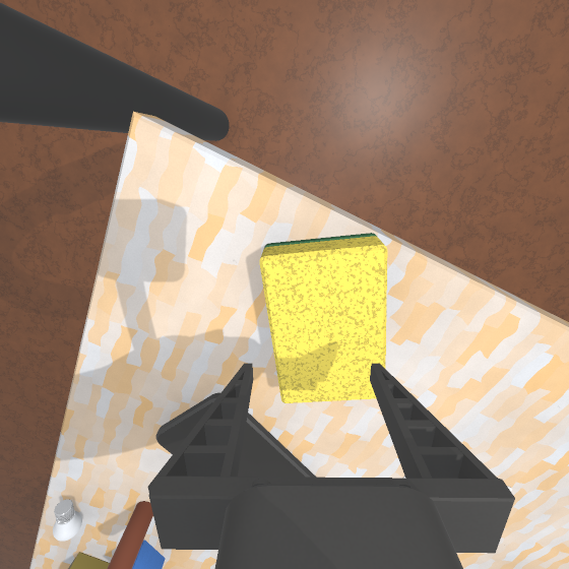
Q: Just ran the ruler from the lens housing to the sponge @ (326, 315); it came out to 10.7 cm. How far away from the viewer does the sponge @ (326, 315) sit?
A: 10.7 cm
